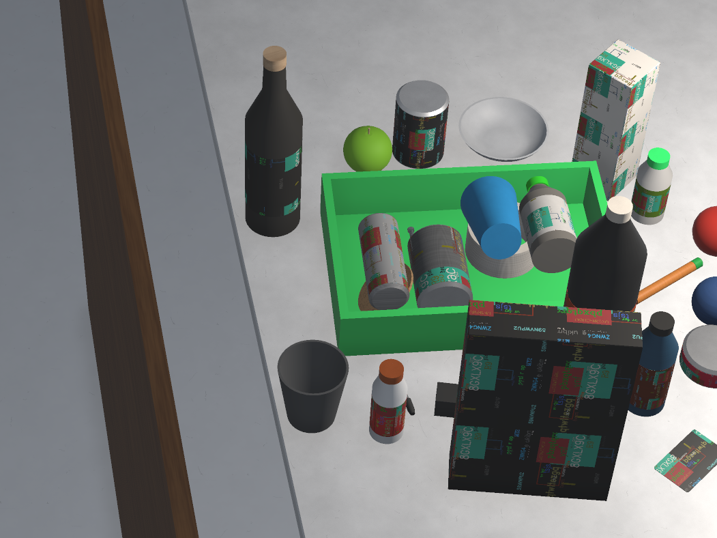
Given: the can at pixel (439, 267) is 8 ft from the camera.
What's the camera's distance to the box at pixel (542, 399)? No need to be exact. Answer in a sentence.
The camera is 7 ft from the box at pixel (542, 399).
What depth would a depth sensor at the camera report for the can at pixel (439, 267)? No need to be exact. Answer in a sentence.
No need to estimate: it's 8 ft.
